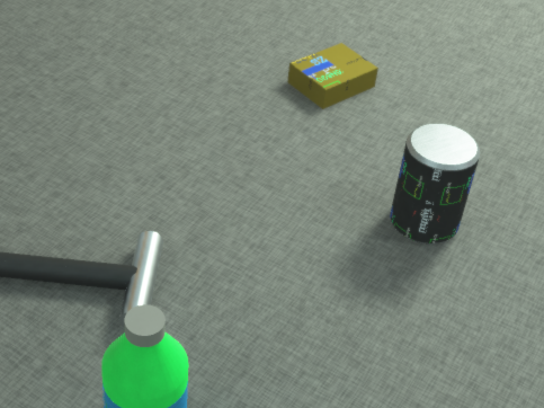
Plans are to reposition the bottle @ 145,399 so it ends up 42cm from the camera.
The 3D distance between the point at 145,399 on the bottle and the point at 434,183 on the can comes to 40.1cm.
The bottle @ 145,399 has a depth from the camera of 71cm.
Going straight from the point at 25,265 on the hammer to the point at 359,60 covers 52.5cm.
